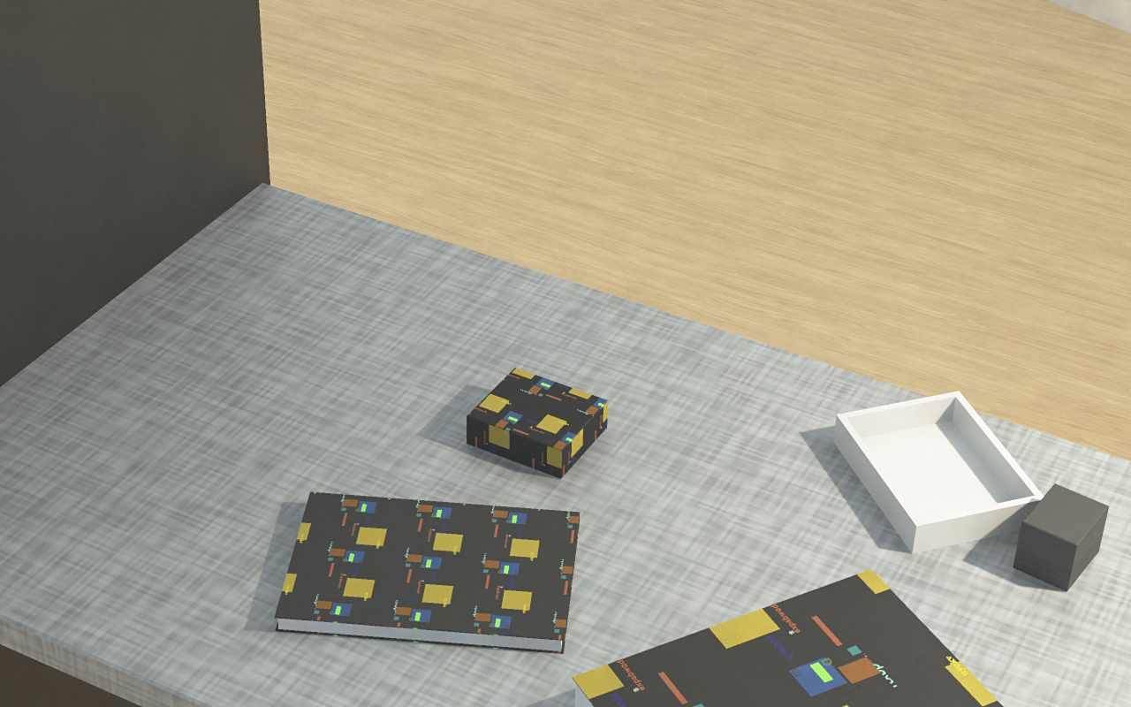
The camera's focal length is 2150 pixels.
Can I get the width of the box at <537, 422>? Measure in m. ~0.09 meters
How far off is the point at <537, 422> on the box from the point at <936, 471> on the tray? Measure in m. ~0.31 meters
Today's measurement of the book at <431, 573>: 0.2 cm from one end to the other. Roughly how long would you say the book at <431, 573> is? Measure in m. 0.2 cm can't be right. It looks like about 0.2 meters.
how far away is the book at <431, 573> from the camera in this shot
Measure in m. ~1.52 meters
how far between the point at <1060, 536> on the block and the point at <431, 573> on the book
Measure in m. ~0.45 meters
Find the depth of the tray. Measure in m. ~1.64 meters
